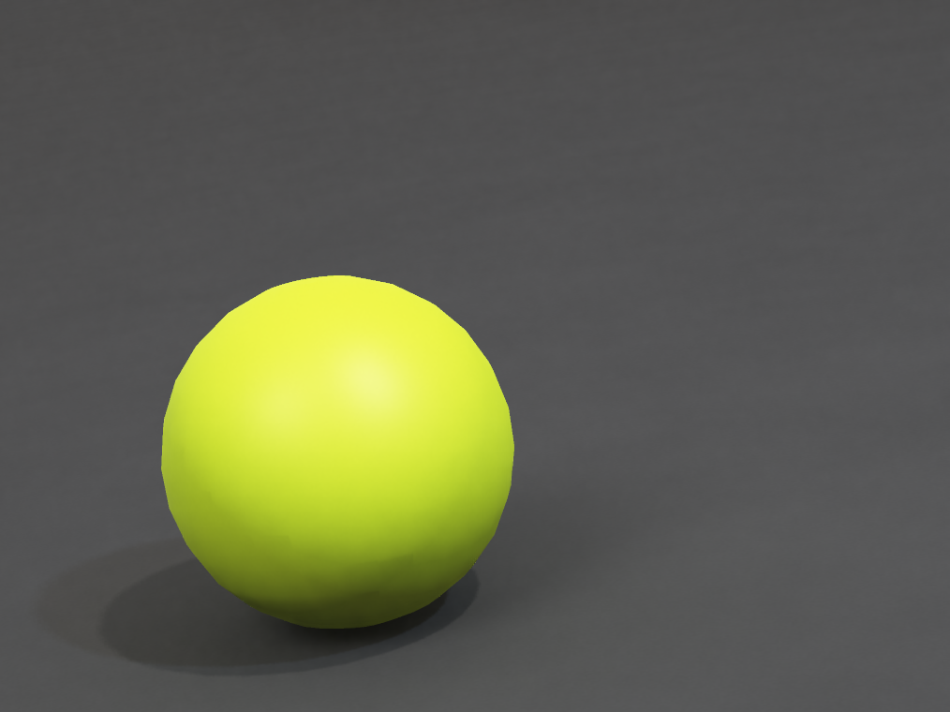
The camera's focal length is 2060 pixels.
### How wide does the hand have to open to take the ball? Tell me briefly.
I'd estimate 6.5cm.

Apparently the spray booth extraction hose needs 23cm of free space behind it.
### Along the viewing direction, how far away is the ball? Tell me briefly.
It's 35.8cm away.

